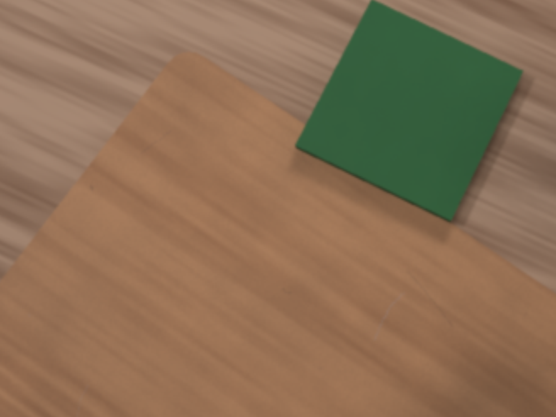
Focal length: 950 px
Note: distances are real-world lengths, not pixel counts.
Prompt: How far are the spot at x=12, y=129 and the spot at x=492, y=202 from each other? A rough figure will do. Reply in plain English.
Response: Around 6 inches.

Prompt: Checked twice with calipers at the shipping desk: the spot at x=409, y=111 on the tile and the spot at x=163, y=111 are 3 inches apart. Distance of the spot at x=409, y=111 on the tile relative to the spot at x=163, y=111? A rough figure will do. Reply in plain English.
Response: 3 inches, going by the figure you gave.

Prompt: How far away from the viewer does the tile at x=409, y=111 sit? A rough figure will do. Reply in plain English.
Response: 11 inches from the camera.

